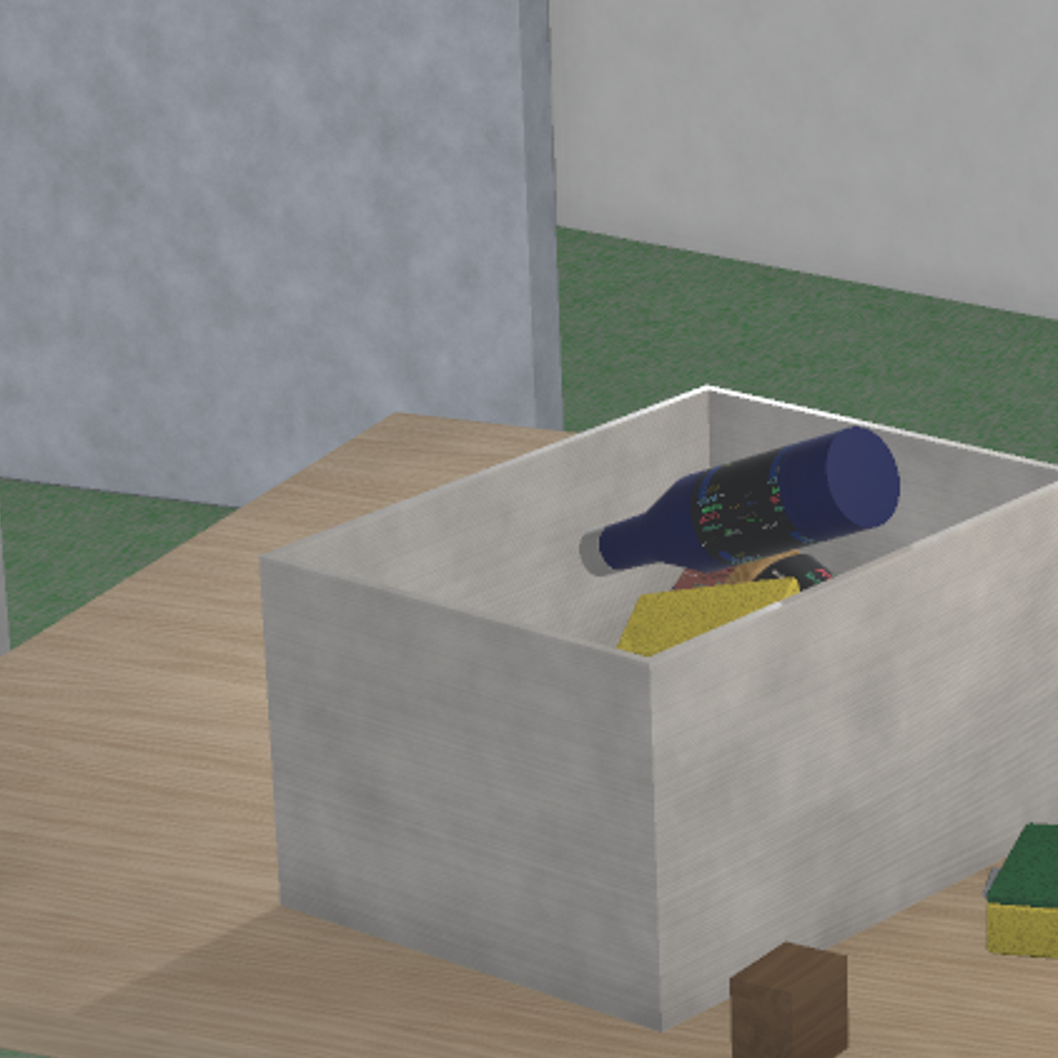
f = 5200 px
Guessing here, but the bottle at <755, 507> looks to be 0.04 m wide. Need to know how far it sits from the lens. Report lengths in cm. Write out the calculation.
Real span ≈ 5.9 cm
Edge pixels: (724, 463), (753, 560)
Apparent span = √((753 - 724)² + (560 - 463)²) = 101 px
Distance from the camera = focal length × real span / apparent span = 5200 × 5.9 / 101 = 303.8 cm
